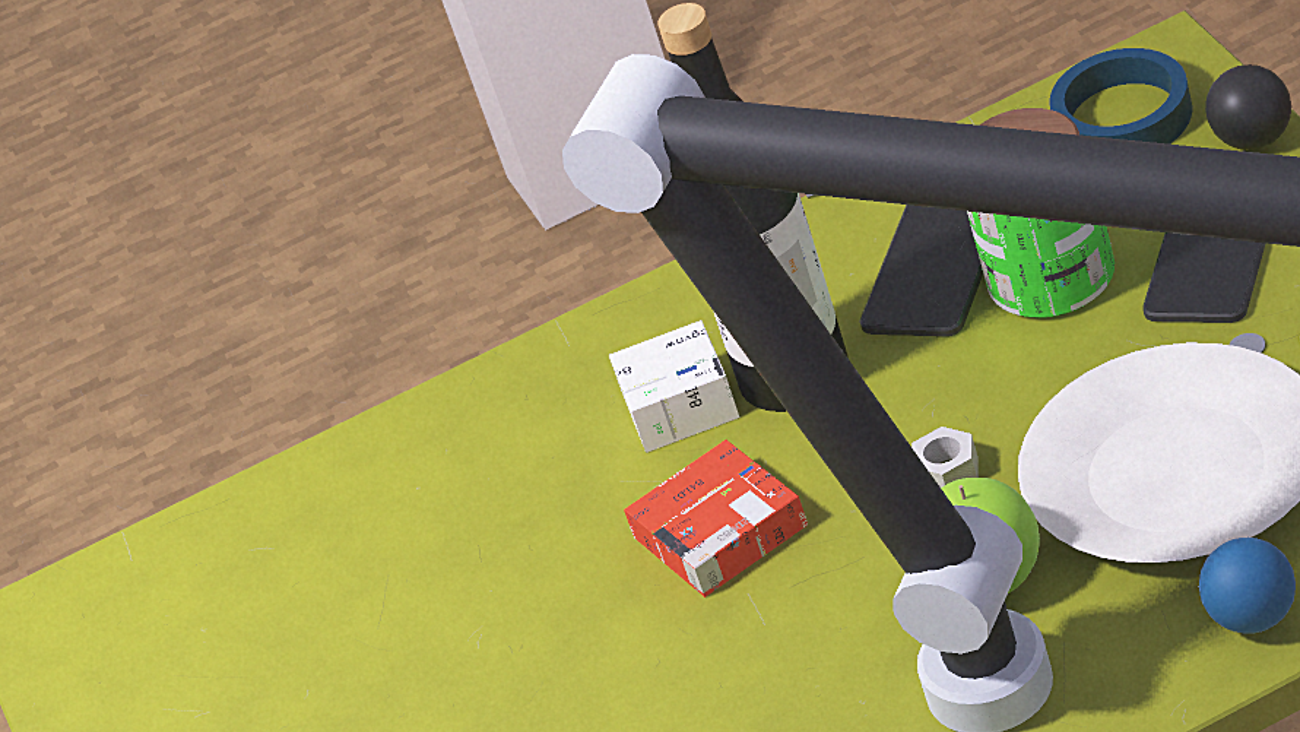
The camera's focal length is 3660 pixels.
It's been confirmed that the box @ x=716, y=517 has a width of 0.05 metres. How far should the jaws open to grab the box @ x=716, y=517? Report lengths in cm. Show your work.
True size ≈ 5.0 cm (given)
No estimate is needed, so the answer is 5.0 cm.
